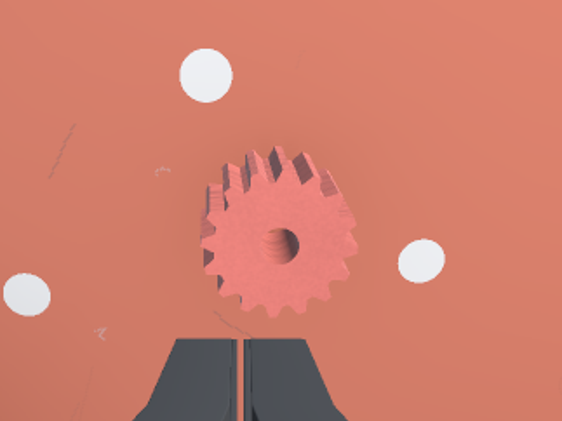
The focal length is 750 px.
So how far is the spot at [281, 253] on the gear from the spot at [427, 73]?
~1.7 in
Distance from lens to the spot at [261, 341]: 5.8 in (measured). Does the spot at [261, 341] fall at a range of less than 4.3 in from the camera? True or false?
False
